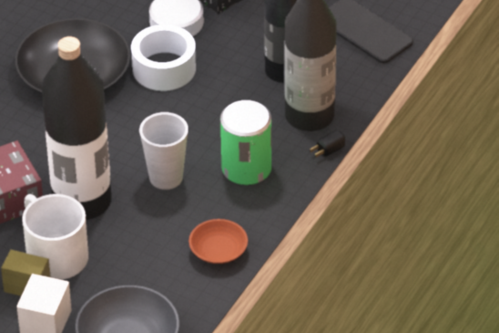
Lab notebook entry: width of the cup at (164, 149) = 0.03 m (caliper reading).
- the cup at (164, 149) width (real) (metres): 0.03
